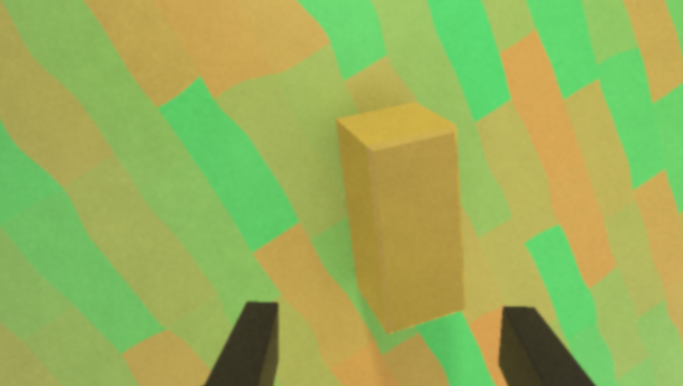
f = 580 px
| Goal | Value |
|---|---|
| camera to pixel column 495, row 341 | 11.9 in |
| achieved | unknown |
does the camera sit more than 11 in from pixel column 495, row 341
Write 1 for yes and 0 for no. 0
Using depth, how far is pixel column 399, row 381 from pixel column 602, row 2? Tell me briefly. Around 6.2 in.
